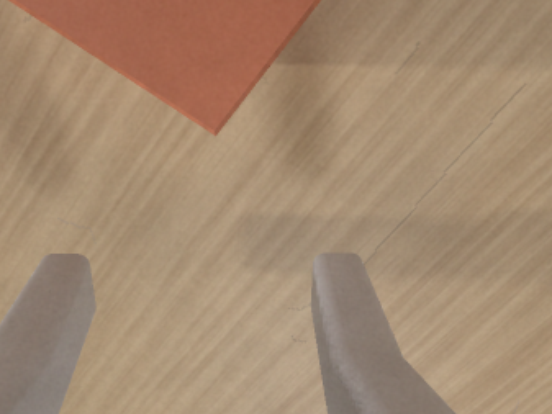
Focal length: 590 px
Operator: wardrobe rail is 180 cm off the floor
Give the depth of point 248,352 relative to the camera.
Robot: 15.4 cm
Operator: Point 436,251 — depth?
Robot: 14.2 cm
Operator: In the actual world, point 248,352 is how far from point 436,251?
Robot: 5.4 cm
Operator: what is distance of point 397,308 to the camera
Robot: 15 cm
